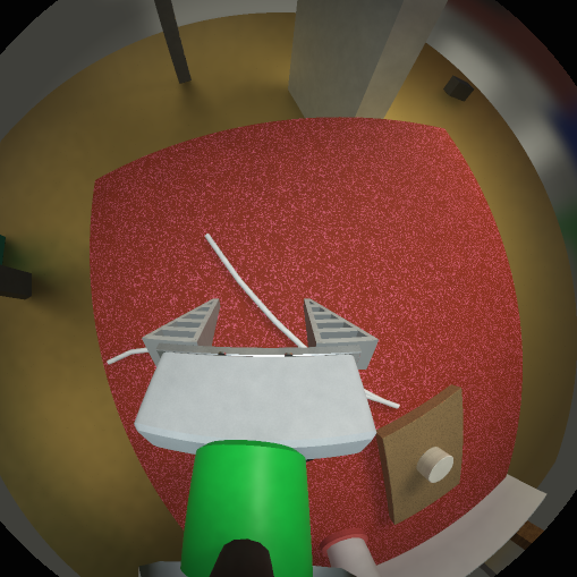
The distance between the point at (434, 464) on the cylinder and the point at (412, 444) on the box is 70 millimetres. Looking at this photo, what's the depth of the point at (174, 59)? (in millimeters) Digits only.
1221
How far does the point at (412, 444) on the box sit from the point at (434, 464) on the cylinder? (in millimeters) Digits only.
70
